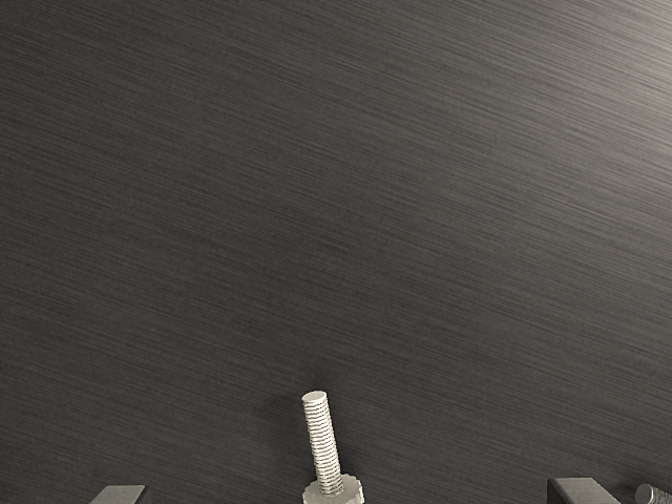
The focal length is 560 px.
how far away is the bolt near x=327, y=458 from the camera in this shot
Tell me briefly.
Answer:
Roughly 0.132 m.
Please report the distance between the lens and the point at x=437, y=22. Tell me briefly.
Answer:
0.127 m.
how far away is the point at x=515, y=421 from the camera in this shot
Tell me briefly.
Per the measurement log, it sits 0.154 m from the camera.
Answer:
The answer is 0.154 m.
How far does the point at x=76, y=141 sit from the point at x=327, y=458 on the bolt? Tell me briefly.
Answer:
It comes to 0.103 m.
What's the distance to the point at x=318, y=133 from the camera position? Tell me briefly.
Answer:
Depth: 0.143 m.
